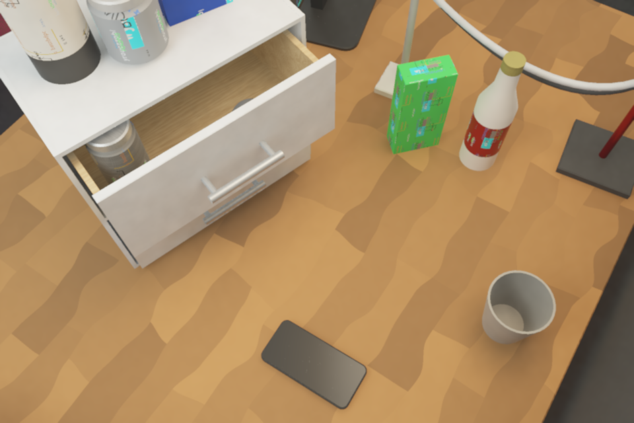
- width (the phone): 2.7 inches
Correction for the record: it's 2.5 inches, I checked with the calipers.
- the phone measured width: 2.5 inches
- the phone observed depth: 30.4 inches
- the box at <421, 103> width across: 3.2 inches
